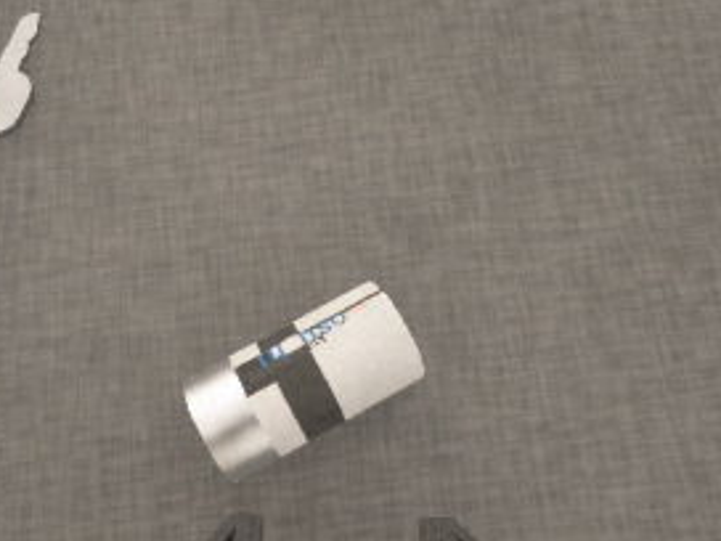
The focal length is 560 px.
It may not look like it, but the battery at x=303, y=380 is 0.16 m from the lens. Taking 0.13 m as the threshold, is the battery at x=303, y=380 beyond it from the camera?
yes
